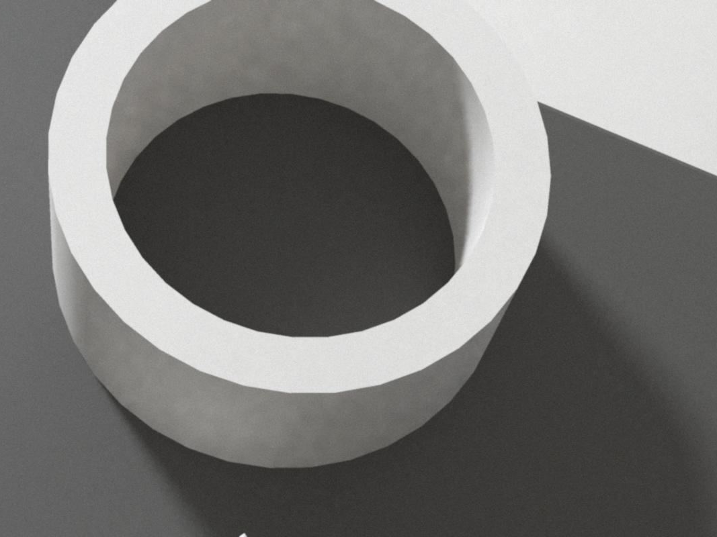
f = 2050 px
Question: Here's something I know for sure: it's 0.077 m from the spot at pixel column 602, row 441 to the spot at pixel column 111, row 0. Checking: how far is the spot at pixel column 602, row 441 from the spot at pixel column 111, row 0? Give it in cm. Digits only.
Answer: 7.7

